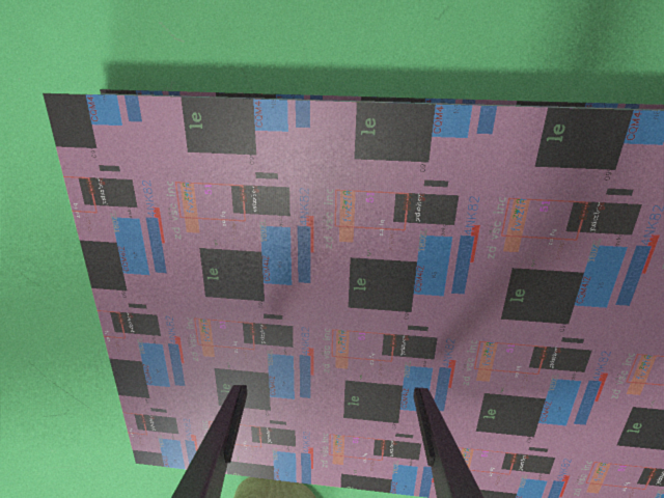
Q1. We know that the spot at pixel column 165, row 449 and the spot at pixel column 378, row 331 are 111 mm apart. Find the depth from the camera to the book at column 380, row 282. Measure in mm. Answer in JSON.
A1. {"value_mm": 131}

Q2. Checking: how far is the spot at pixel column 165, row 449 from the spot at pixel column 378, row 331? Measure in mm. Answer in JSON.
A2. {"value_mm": 111}

